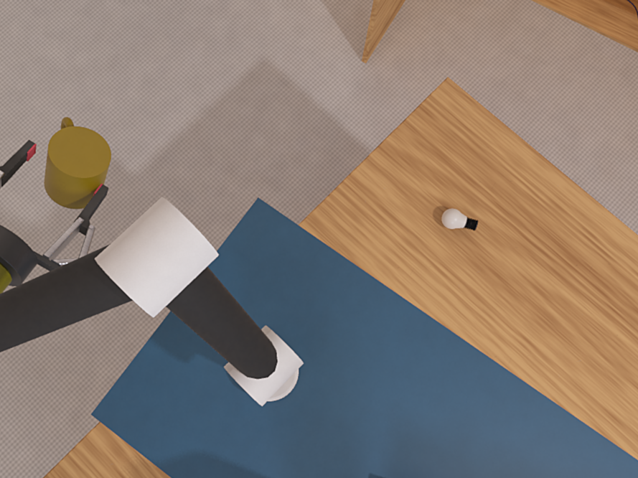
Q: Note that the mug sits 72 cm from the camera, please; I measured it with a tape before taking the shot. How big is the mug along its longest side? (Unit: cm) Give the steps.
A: Distance = 72.0 cm, as given
Edges: (55, 202), (93, 131)
Size in pixels = sqrt((93 - 55)**2 + (202 - 131)**2) = 81 px
Focal length ~ 610 px
Physical size = distance * size in pixels / focal length = 72.0 * 81 / 610 = 9.6 cm
